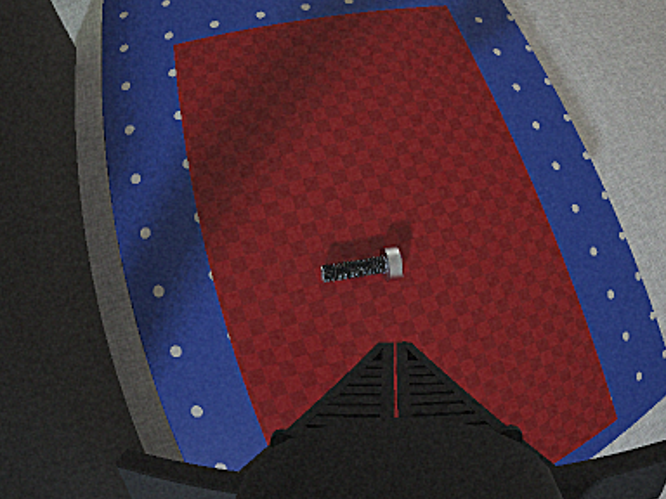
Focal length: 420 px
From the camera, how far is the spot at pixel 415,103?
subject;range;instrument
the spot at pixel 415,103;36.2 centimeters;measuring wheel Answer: 36.2 centimeters
